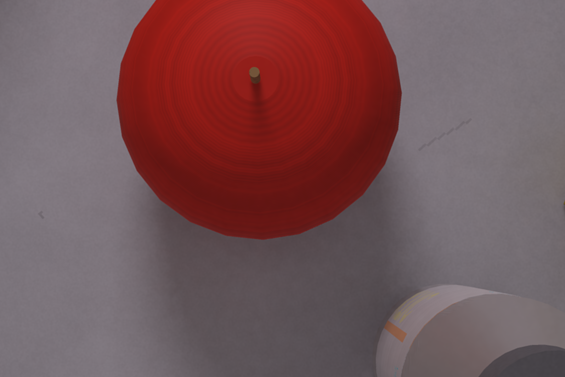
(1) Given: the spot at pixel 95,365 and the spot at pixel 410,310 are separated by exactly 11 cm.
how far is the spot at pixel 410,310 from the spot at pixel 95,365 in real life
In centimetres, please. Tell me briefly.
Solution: 11 centimetres
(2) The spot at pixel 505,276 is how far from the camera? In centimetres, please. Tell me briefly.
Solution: It's 36.6 centimetres away.
